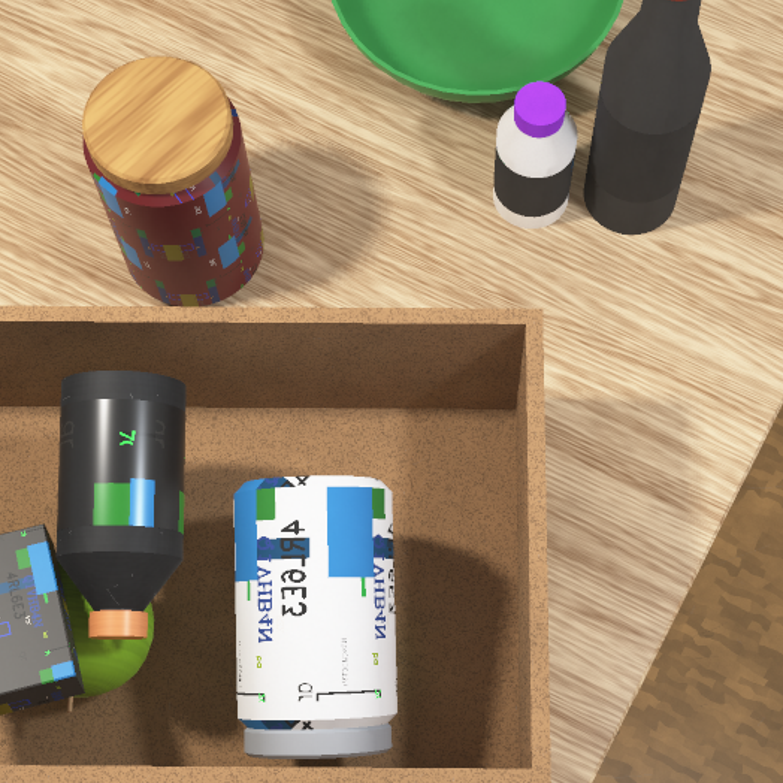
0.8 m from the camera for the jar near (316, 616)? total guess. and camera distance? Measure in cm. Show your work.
True span ≈ 14.4 cm
Endpoints: (311, 475), (318, 758)
Apparent span = √((318 - 311)² + (758 - 475)²) = 283 px
Focal length ≈ 1570 px
Depth = focal length × true span / apparent span = 1570 × 14.4 / 283 = 79.9 cm
